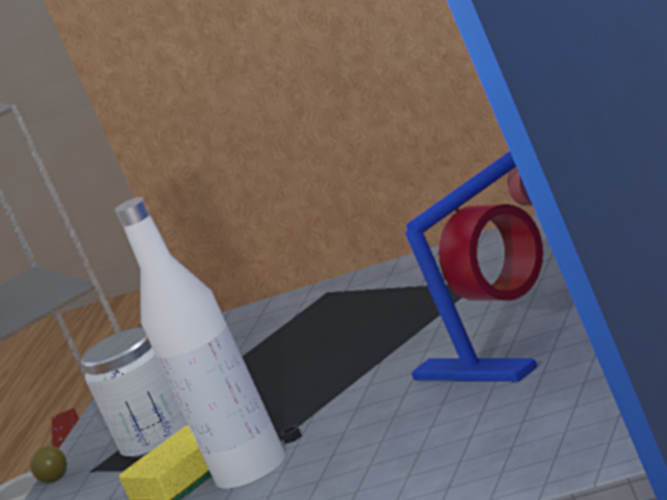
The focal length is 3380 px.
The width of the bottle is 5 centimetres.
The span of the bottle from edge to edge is 5 centimetres.
